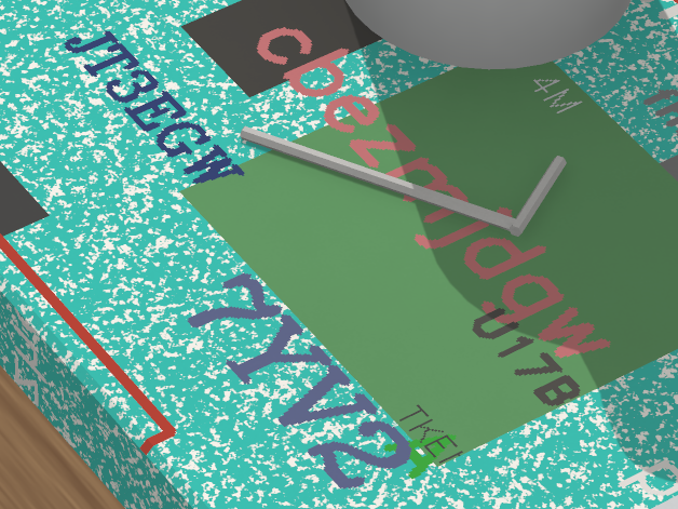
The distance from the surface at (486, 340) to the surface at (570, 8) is 103 mm.
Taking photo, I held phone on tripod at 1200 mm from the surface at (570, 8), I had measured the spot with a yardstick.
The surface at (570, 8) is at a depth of 1200 mm.
